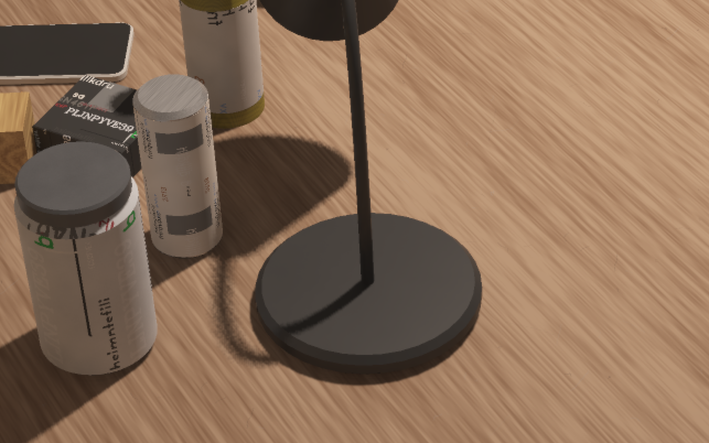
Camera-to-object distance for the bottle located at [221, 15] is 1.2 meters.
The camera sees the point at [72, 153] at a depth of 1.05 meters.
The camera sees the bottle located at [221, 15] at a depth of 1.2 meters.
